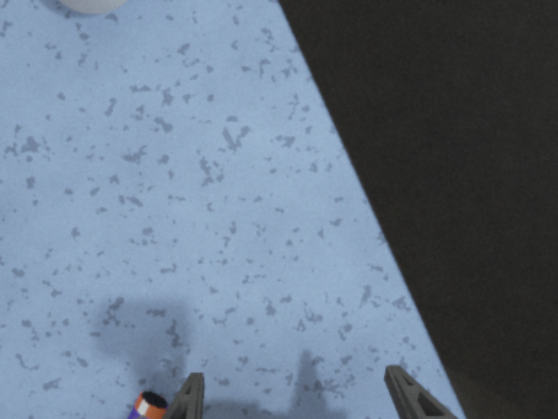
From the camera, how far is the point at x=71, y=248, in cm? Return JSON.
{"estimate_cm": 23.5}
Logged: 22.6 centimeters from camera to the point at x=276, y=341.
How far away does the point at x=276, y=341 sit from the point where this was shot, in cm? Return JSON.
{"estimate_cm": 22.6}
